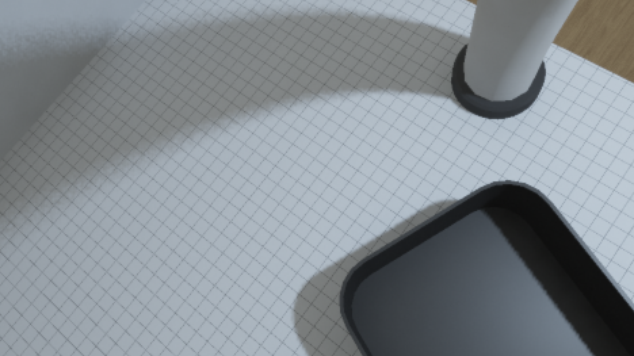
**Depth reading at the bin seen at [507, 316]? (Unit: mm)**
448 mm

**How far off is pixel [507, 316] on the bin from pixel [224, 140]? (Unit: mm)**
338 mm

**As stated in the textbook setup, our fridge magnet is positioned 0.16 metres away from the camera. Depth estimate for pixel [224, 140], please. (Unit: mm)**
560 mm

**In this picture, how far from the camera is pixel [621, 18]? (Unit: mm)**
1279 mm

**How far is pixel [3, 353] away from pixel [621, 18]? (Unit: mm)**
1448 mm

